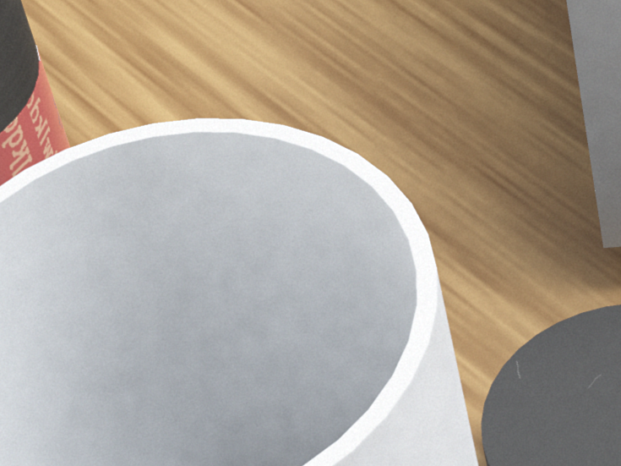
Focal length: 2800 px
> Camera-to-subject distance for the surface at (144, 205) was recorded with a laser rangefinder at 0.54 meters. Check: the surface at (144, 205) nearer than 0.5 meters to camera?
no
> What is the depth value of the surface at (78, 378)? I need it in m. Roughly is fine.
0.56
